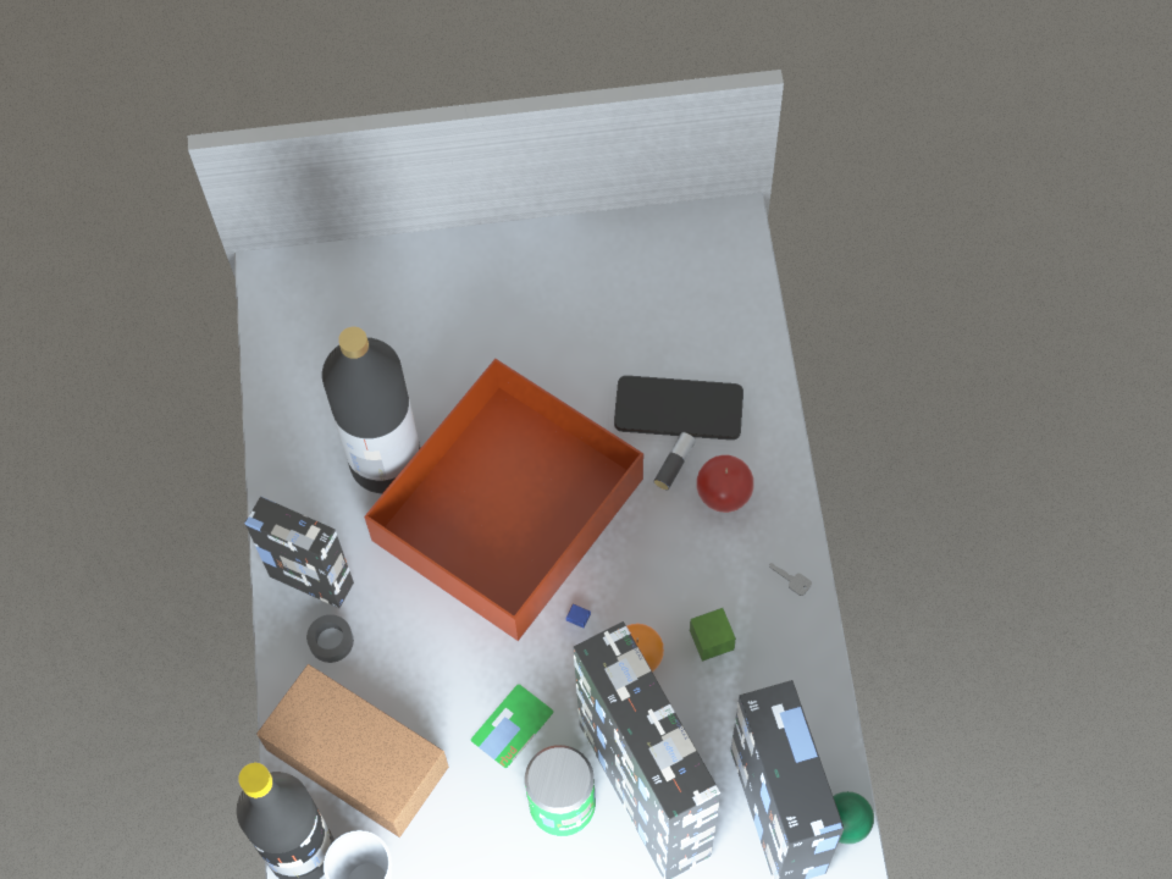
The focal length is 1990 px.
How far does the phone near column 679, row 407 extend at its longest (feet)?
0.5 ft

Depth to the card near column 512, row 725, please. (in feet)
7.4 ft

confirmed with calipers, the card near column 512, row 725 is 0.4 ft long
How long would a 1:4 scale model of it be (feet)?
0.1 ft

